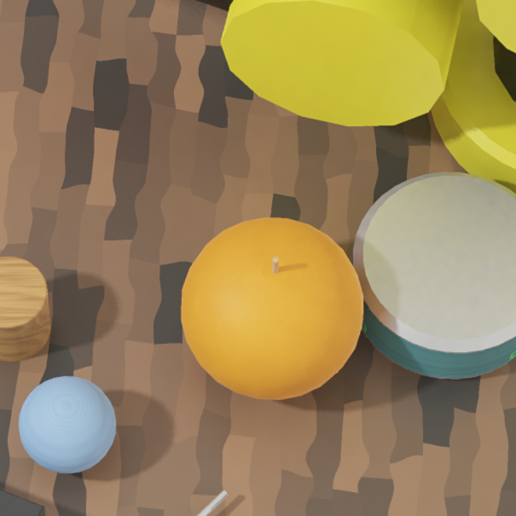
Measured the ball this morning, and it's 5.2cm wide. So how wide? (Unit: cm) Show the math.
Real span ≈ 5.2 cm (as stated)
So the width is 5.2 cm.
